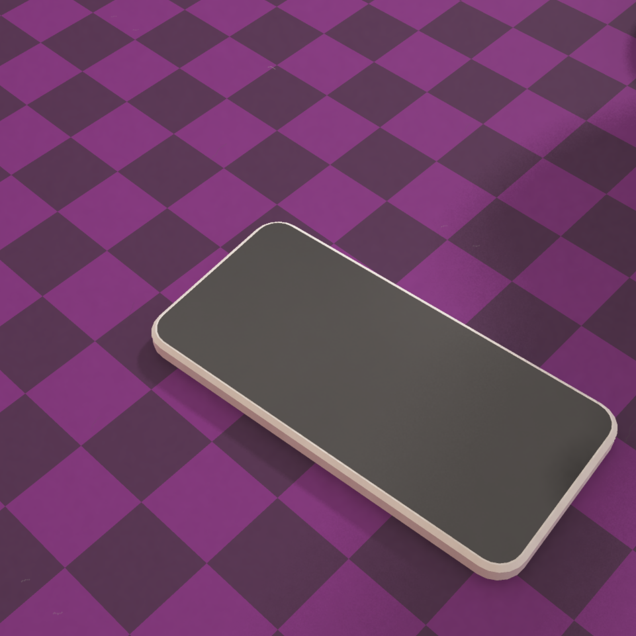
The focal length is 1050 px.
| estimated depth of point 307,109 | 42.3 cm |
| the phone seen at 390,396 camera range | 32.6 cm |
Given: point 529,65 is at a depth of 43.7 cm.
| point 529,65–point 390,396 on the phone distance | 18.2 cm |
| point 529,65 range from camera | 43.7 cm |
